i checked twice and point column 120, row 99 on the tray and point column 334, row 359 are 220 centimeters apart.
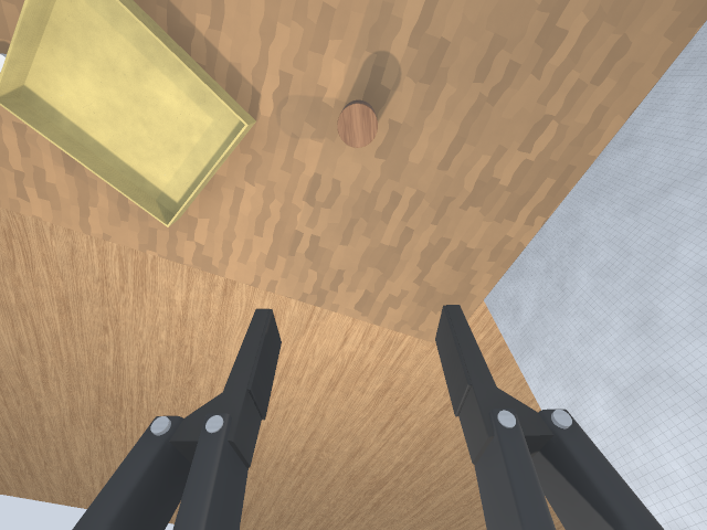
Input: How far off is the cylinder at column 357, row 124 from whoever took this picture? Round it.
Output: 47 centimeters from the camera.
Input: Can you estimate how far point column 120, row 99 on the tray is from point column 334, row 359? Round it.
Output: Straight line: 220 centimeters.
